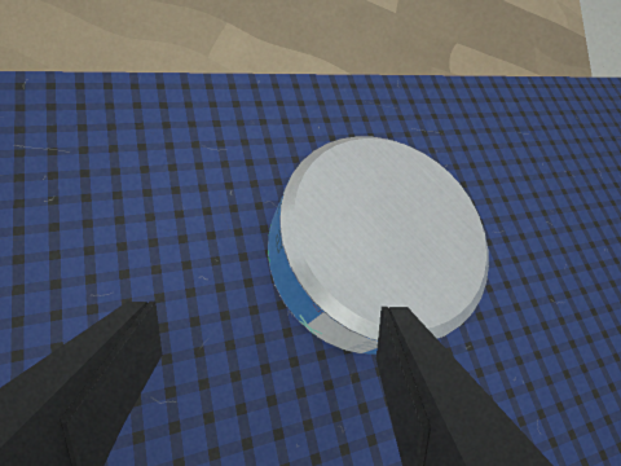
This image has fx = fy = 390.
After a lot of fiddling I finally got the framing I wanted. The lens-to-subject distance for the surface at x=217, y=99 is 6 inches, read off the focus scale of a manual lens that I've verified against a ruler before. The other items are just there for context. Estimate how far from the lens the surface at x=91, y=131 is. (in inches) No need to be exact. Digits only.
5
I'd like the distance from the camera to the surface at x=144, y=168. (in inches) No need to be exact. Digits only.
5
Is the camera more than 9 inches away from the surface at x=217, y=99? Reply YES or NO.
NO
